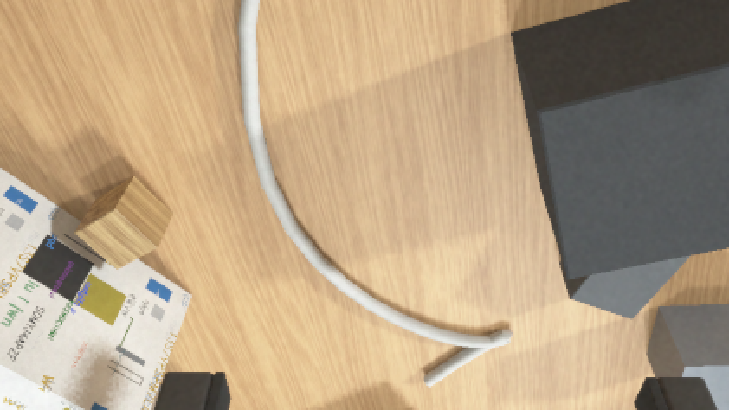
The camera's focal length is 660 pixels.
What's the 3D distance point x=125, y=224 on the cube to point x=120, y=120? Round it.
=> 4 centimetres
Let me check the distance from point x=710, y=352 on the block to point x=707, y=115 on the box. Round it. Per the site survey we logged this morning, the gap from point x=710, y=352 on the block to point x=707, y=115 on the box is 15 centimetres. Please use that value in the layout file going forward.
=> 15 centimetres
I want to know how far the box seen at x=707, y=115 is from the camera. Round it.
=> 19 centimetres
